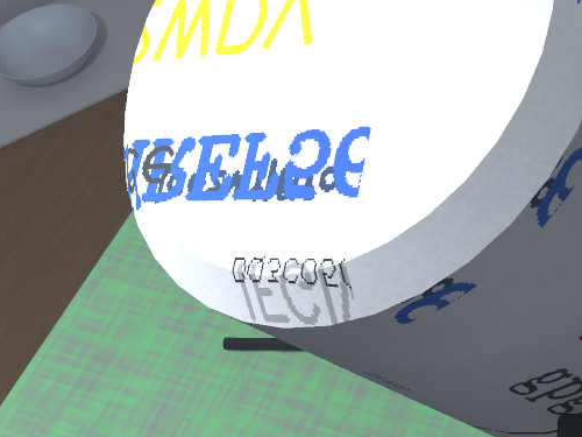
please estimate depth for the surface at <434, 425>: roughly 62.9 centimetres
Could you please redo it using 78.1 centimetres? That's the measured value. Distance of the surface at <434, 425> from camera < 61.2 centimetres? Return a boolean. false
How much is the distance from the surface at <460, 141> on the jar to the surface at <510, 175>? roughly 1 centimetre
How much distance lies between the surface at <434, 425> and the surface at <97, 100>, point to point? roughly 184.1 centimetres
